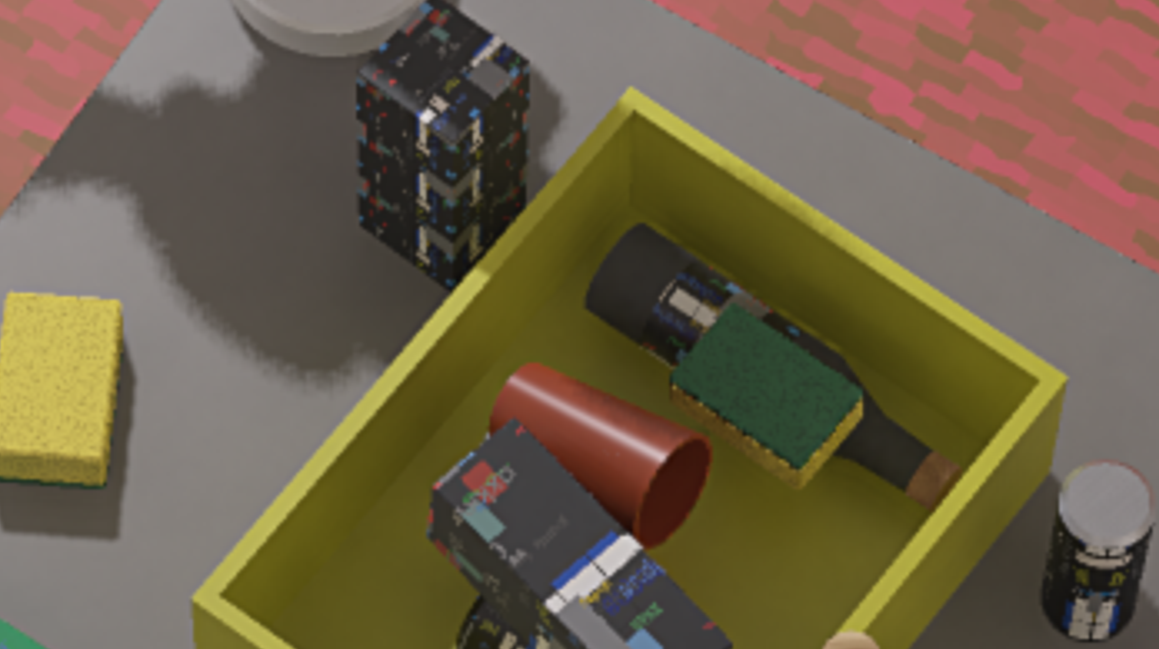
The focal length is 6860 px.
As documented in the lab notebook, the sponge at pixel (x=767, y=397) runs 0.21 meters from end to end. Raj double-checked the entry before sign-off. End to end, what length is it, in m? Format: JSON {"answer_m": 0.21}
